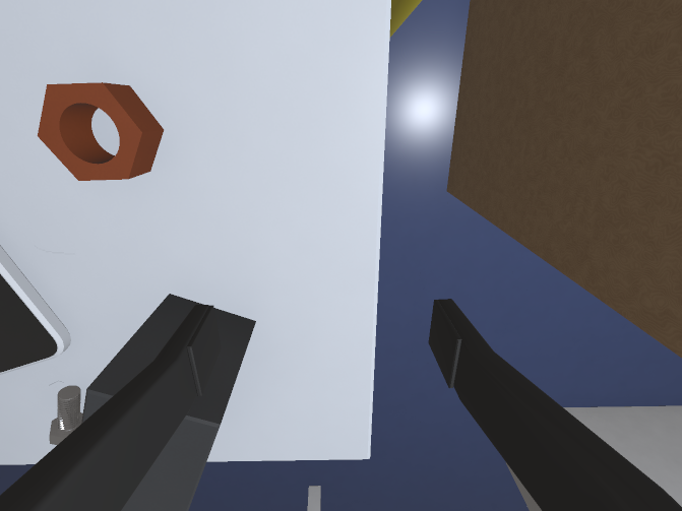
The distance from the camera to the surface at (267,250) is 0.15m.
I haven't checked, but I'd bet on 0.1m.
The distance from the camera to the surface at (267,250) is 0.15m.
